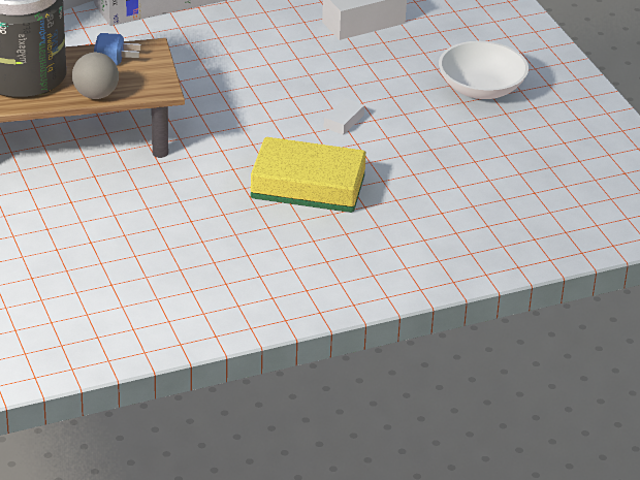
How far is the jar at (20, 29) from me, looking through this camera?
1.83 meters
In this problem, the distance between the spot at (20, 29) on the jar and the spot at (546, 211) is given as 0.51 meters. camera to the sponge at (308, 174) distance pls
1.88 meters
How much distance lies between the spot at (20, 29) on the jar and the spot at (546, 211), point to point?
0.51 meters
